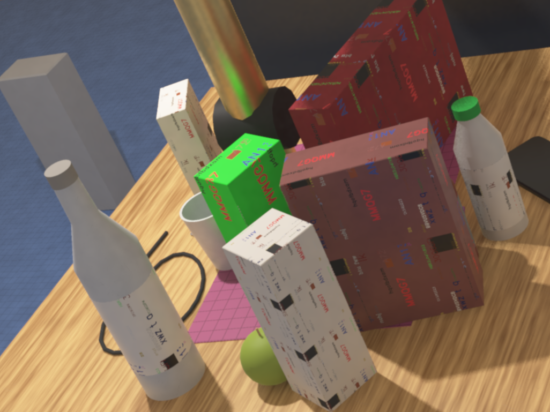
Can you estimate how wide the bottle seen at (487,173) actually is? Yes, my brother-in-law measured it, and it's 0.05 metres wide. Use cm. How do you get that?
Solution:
Real size = 5.0 cm (as stated)
There's nothing to calculate: the width is 5.0 cm.
